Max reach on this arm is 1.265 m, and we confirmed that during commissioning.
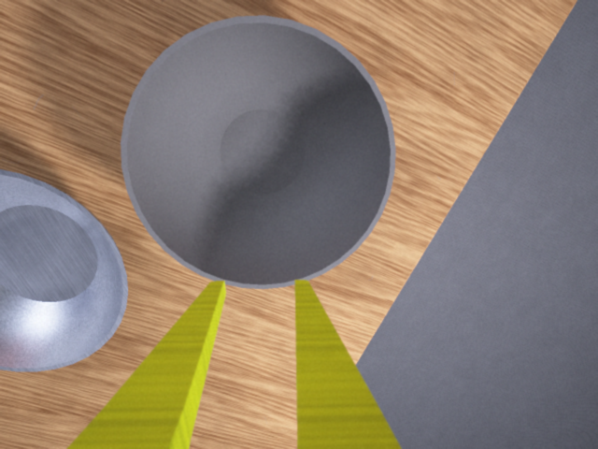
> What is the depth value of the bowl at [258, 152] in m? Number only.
0.245
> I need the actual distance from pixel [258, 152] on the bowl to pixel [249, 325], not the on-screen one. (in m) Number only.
0.143
